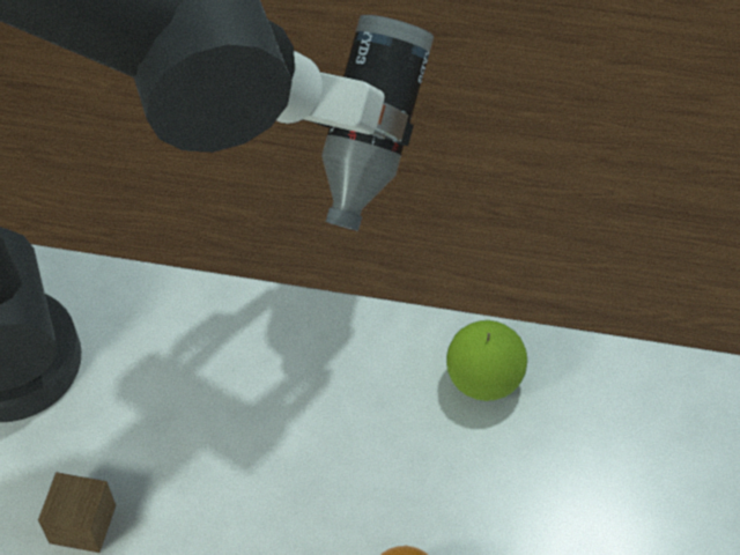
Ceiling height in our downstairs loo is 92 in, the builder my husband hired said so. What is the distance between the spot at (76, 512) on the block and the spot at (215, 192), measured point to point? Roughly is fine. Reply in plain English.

The distance from the spot at (76, 512) on the block to the spot at (215, 192) is 45 in.

